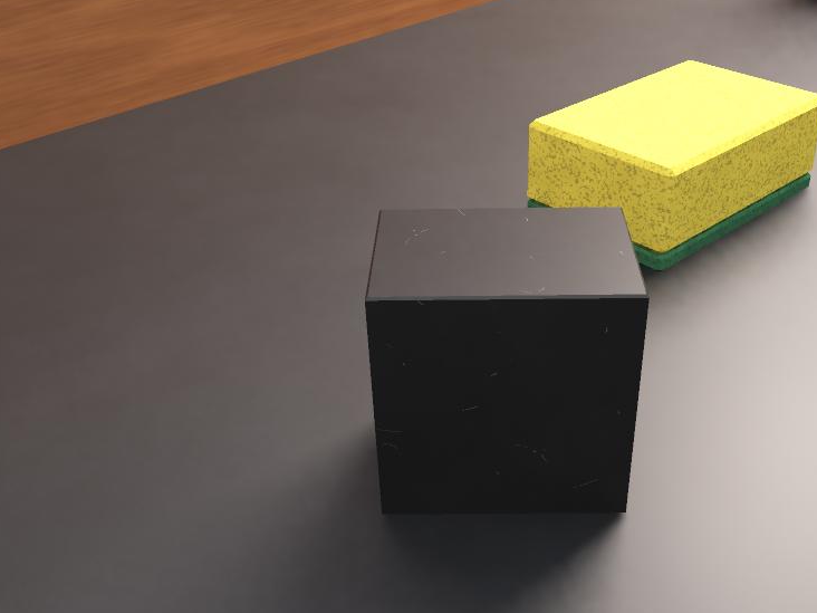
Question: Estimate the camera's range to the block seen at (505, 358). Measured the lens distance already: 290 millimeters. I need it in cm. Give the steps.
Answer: Distance from the camera = 29.0 cm, as given
So the depth is 29.0 cm.
